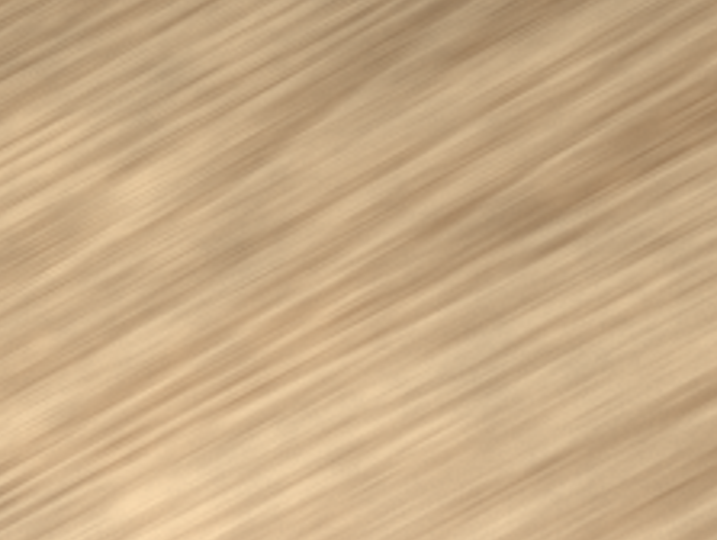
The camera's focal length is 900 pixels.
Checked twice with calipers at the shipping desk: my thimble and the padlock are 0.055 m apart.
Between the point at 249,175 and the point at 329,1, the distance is 0.091 m.
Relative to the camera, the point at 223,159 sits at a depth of 0.344 m.
